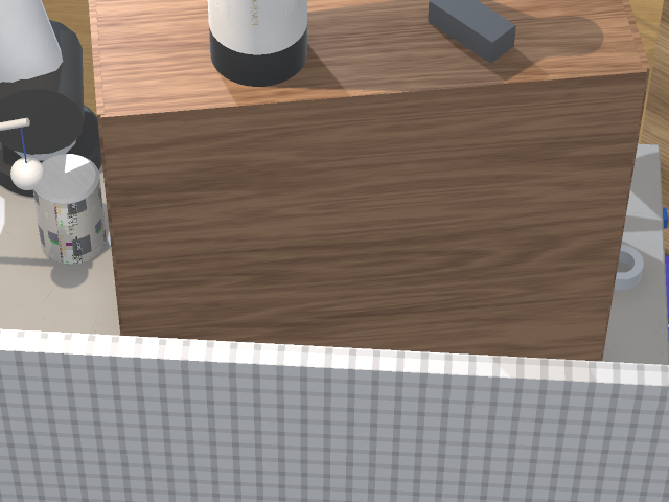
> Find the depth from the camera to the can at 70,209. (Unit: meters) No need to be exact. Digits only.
2.4
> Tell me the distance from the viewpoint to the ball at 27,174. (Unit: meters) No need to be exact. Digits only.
2.3
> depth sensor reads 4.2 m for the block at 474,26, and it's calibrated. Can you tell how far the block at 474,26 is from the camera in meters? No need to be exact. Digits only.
4.2
